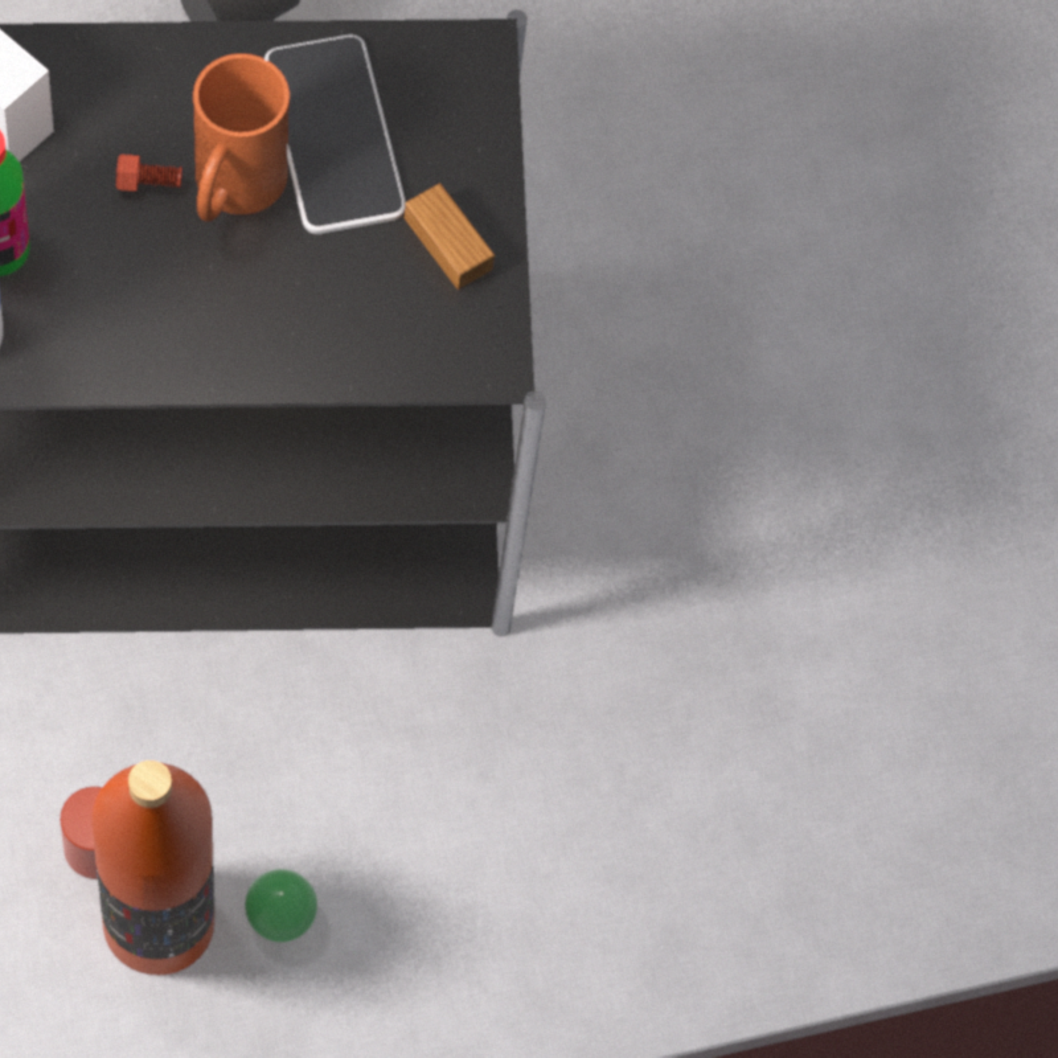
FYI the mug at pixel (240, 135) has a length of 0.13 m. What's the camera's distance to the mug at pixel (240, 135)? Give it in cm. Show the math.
Real size ≈ 13.0 cm (as stated)
Edge pixels: (241, 54), (241, 213)
Size in pixels = 213 - 54 = 159 px
Focal length ≈ 3940 px
Distance from the camera = focal length * real size / size in pixels = 3940 * 13.0 / 159 = 322.1 cm
